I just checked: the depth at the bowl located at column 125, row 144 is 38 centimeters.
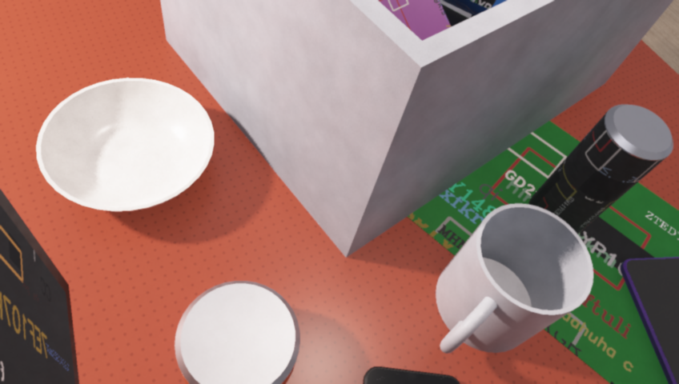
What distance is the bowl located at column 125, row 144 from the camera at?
From what you told me, 38 centimeters.

